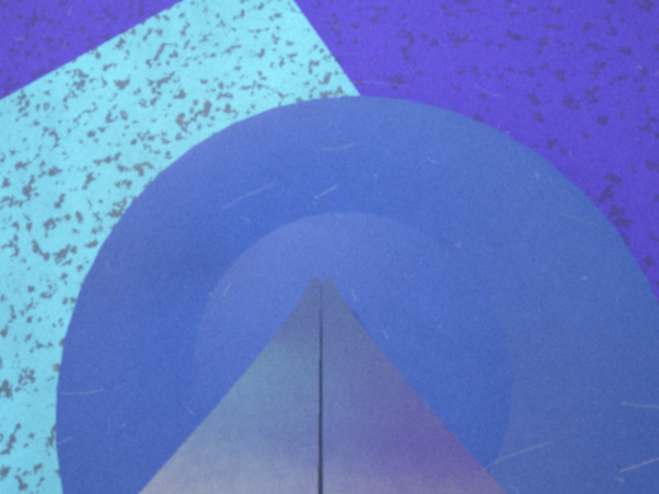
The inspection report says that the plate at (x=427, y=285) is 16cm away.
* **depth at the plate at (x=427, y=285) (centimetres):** 16
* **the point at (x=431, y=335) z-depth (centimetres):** 15.6
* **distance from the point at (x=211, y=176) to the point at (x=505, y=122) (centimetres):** 13
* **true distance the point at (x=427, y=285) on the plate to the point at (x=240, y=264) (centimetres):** 7.7
